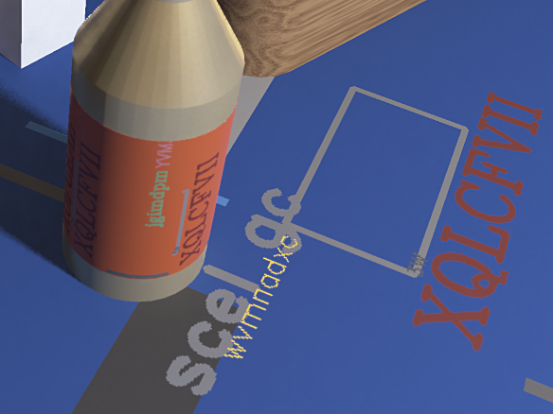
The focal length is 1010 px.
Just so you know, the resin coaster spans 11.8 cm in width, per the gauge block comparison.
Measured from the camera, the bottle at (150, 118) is 34.9 cm away.
